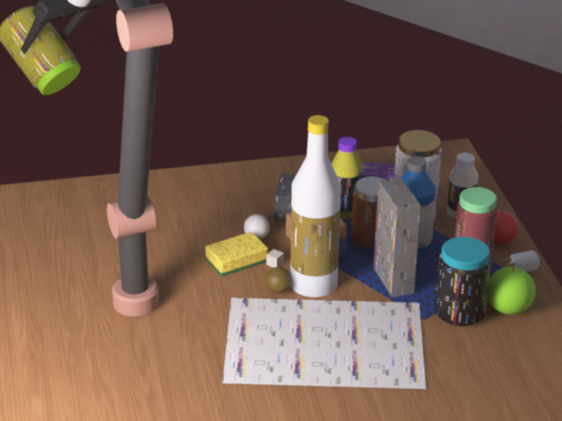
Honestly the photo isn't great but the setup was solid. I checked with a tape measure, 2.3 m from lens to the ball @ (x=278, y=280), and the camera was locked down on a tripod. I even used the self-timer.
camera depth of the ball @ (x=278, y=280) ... 2.3 m
